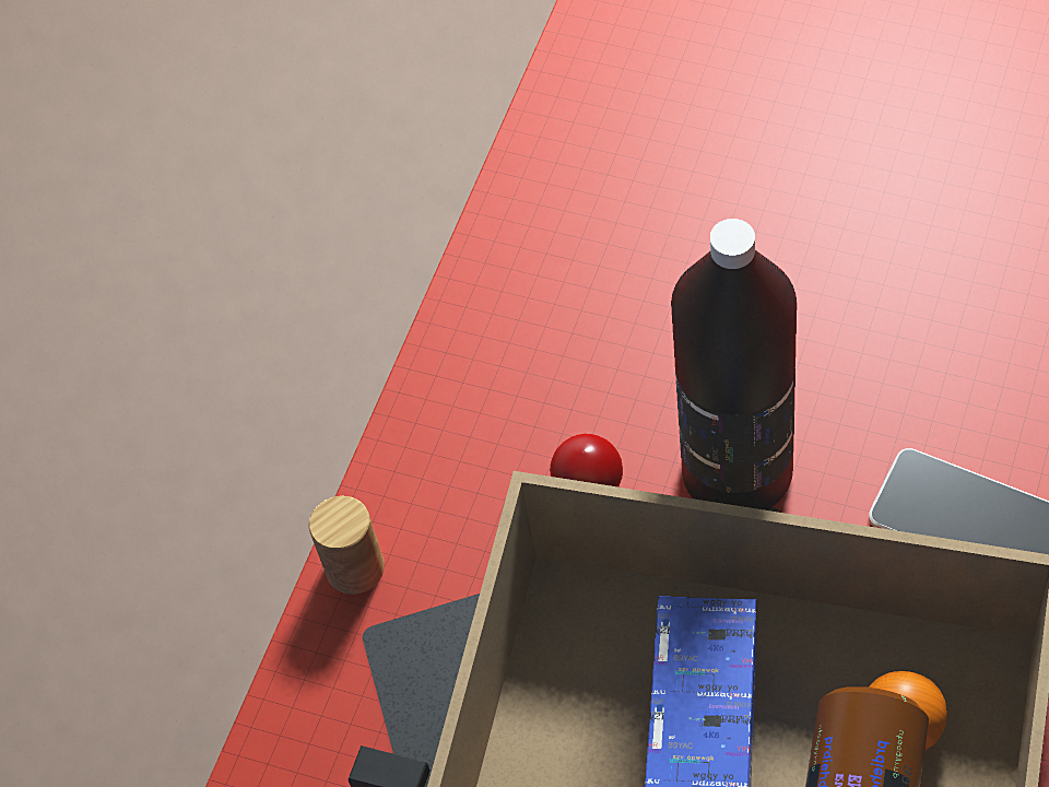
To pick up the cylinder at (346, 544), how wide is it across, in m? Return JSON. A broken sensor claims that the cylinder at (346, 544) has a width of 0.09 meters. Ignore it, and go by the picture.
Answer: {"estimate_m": 0.04}
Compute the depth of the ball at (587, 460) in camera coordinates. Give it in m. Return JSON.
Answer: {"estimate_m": 1.64}
